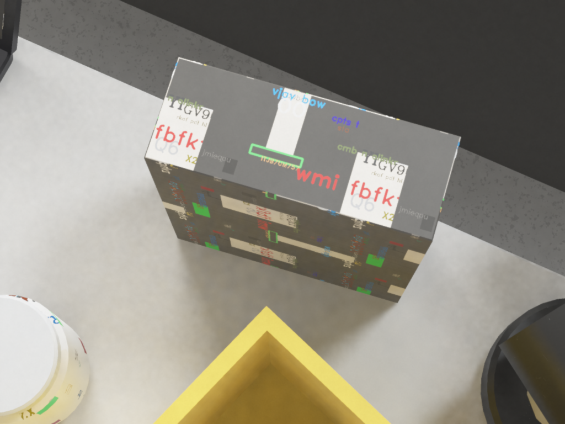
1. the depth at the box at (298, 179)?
Approximately 64 centimetres.
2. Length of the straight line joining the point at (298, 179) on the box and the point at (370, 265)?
12 centimetres
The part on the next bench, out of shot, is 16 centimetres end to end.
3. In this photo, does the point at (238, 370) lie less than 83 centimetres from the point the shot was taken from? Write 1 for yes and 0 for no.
1
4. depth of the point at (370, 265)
About 74 centimetres.
